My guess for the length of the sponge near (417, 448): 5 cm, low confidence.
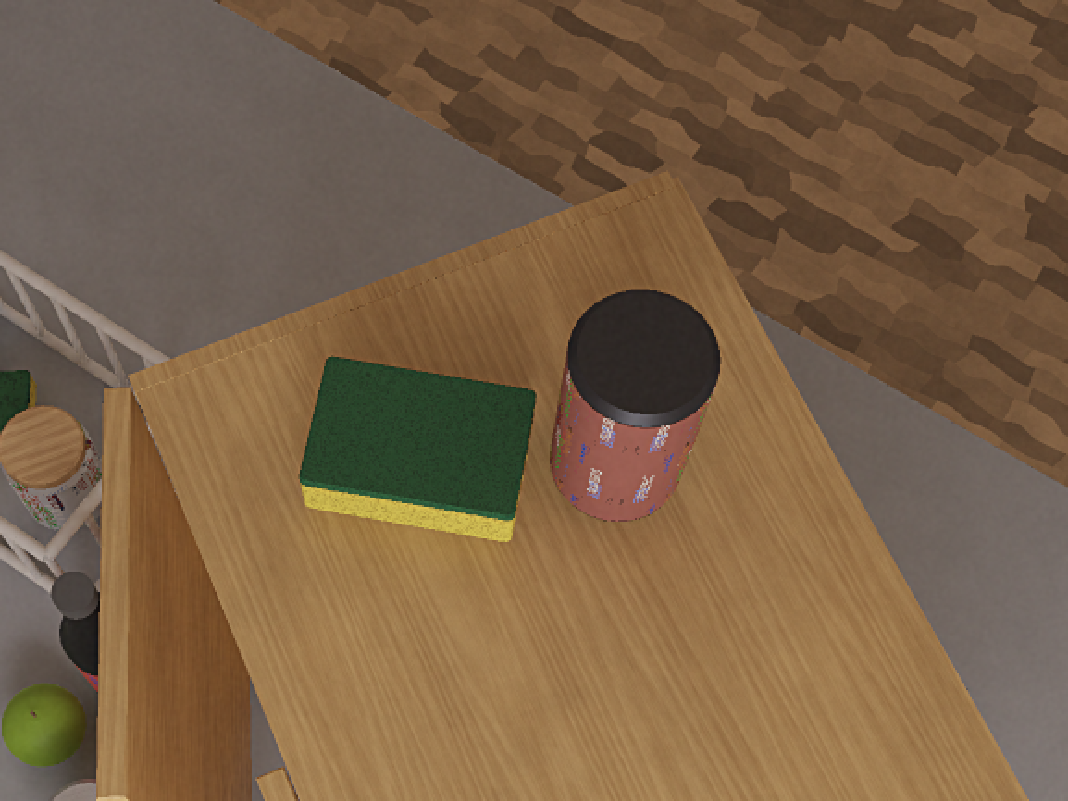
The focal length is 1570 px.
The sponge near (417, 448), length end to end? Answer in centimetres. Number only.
10
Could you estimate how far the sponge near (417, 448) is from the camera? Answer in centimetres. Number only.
75
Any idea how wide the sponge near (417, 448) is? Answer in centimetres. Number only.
7
